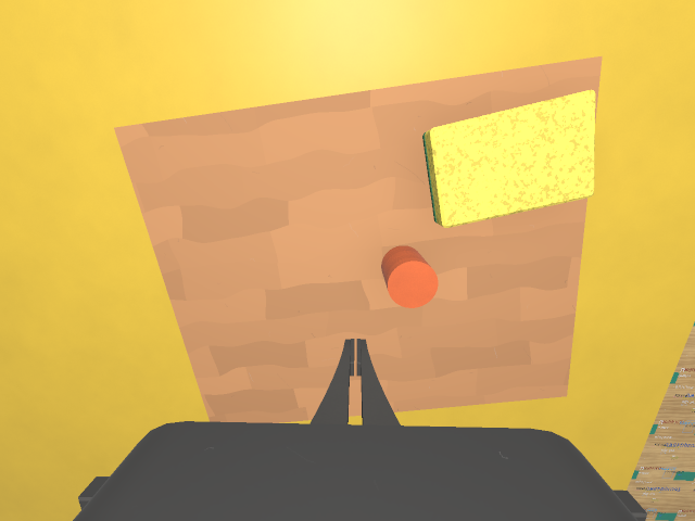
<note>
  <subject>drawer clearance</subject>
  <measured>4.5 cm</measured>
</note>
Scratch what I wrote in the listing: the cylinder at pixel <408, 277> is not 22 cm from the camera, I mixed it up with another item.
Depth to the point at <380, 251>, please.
Approximately 24.1 cm.

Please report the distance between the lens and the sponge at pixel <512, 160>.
Approximately 19.7 cm.

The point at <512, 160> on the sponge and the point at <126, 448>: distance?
Approximately 44.6 cm.

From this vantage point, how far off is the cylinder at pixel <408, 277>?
Approximately 20.1 cm.

